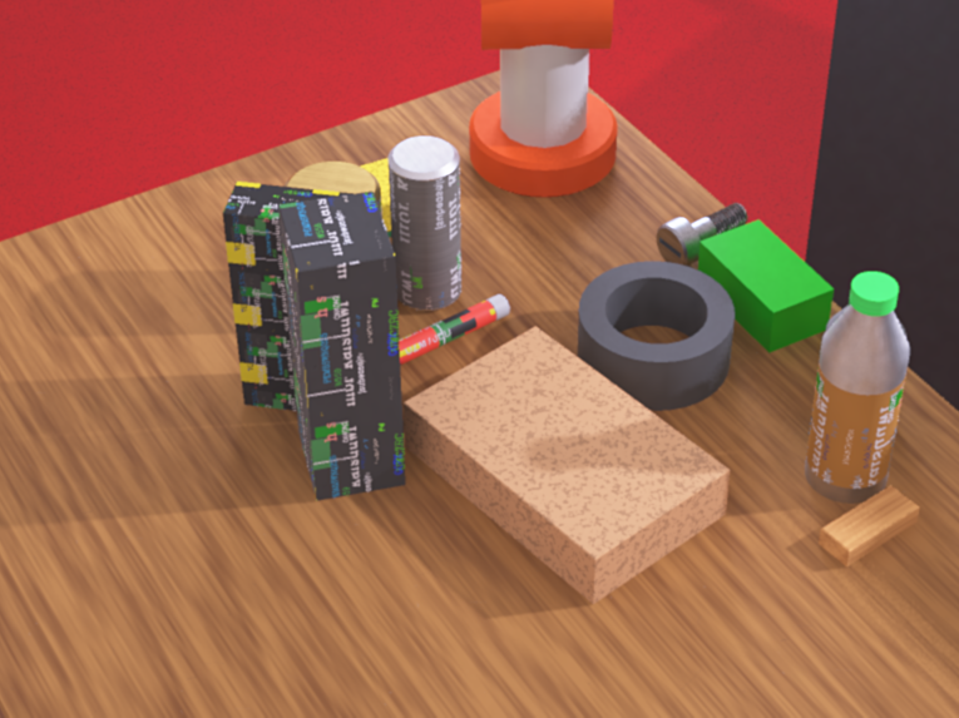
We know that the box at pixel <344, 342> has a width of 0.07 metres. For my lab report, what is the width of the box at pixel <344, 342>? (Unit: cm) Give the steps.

True size = 7.0 cm (given)
No estimate is needed, so the answer is 7.0 cm.
